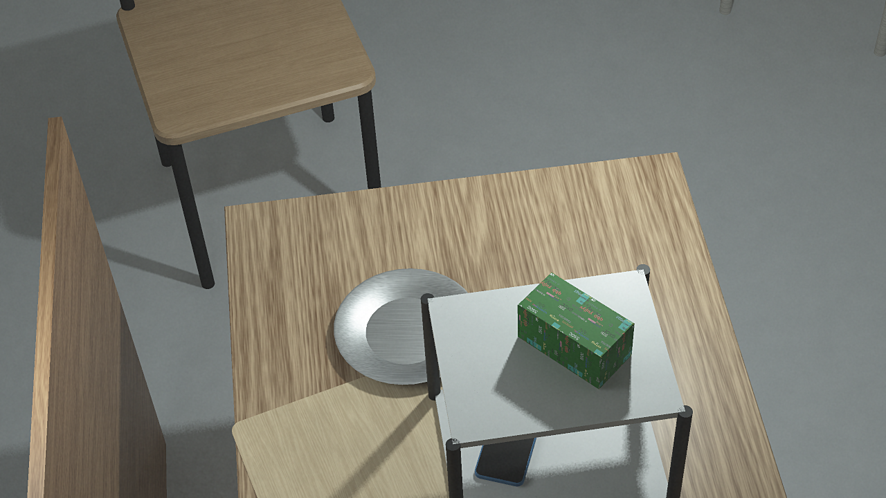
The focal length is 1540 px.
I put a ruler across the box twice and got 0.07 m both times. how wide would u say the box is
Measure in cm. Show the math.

Actual span = 7.0 cm, as given
No estimate is needed, so the answer is 7.0 cm.
